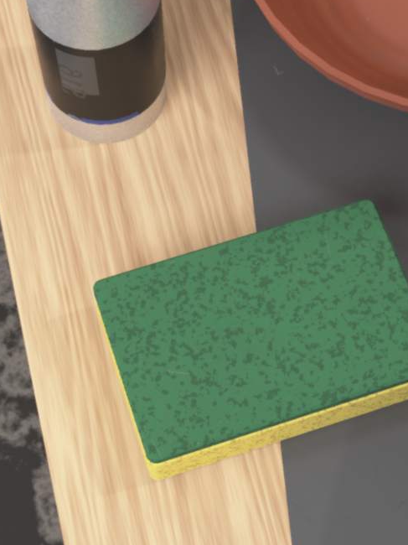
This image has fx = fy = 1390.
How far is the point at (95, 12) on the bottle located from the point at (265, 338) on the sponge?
I'd say 0.127 metres.
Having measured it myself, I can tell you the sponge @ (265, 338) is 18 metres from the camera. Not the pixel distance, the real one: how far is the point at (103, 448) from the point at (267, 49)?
Close to 0.18 metres.
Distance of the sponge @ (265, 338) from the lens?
It looks closer to 0.489 metres, so I'd double-check that 18 metres.
